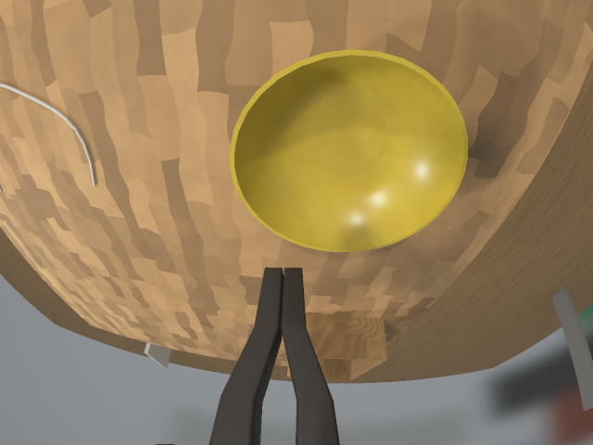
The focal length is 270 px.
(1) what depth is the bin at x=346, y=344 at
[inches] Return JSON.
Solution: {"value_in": 15}
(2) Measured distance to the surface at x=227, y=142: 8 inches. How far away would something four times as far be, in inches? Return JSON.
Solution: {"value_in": 32}
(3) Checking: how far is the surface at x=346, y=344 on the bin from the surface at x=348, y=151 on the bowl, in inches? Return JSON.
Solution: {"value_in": 12}
